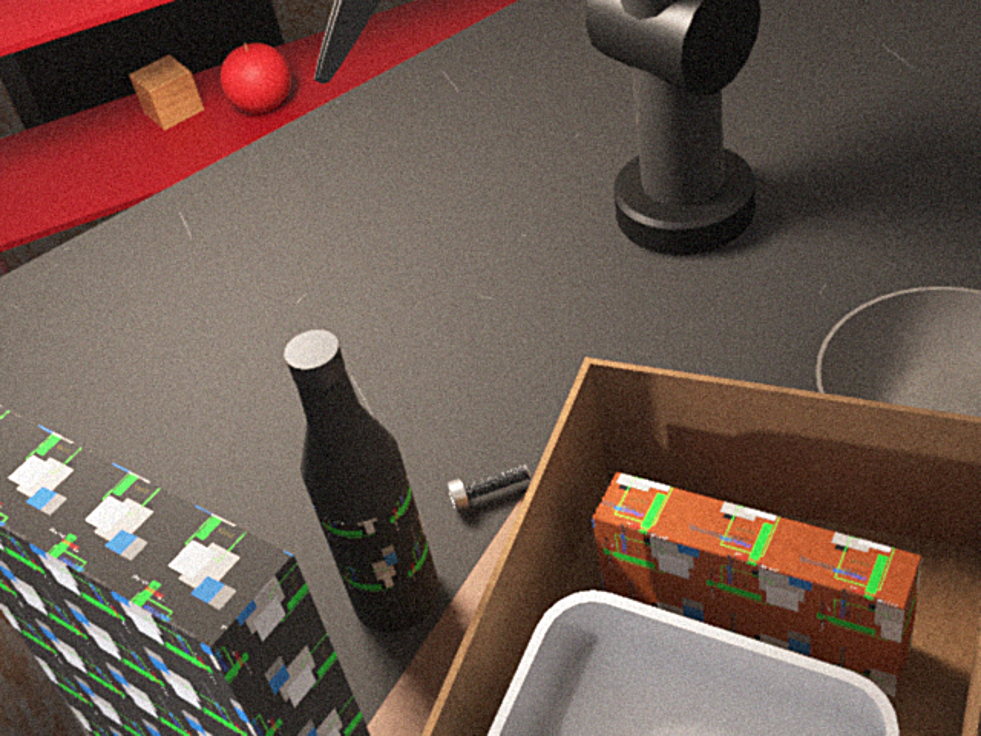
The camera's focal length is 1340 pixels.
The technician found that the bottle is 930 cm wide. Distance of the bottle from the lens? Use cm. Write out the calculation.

930 cm can't be right, so I'll go by the picture.
Physical size ≈ 5.7 cm
Opposite edges: (310, 498), (401, 463)
Size in pixels = √((401 − 310)² + (498 − 463)²) = 97 px
Depth = focal length × physical size ÷ size in pixels = 1340 × 5.7 ÷ 97 = 78.7 cm
